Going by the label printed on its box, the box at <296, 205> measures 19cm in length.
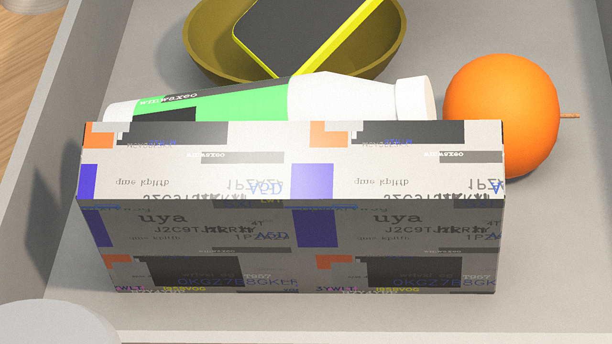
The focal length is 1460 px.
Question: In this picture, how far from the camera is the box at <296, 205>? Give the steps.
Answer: Actual size = 19.0 cm (your figure)
Edge pixels: (79, 207), (504, 207)
Apparent size = 504 - 79 = 425 px
Depth = focal length × actual size / apparent size = 1460 × 19.0 / 425 = 65.3 cm
